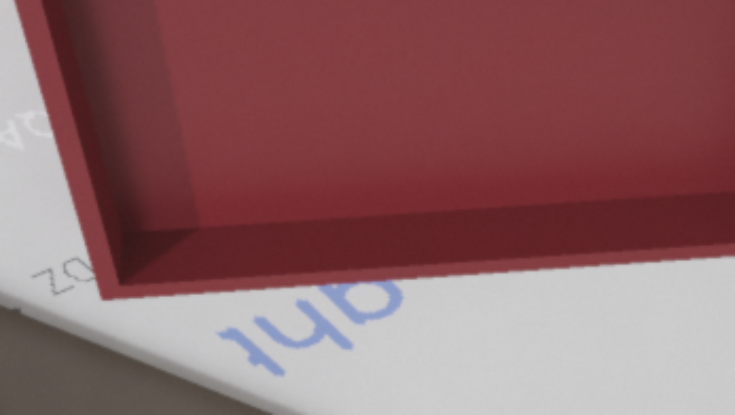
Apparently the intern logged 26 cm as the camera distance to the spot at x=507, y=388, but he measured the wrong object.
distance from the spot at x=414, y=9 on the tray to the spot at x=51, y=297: 8.7 cm.
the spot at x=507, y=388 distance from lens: 31.4 cm.
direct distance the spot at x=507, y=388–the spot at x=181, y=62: 10.1 cm.
